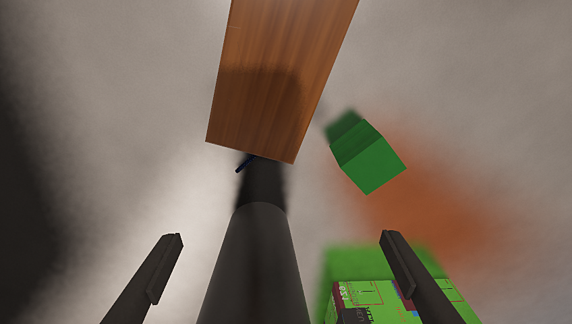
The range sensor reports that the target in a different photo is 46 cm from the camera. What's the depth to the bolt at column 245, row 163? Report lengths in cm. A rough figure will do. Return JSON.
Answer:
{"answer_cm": 15}
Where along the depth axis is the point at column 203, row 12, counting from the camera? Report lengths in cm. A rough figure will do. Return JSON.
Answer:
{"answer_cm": 11}
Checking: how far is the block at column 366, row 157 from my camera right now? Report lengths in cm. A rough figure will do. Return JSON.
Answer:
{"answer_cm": 13}
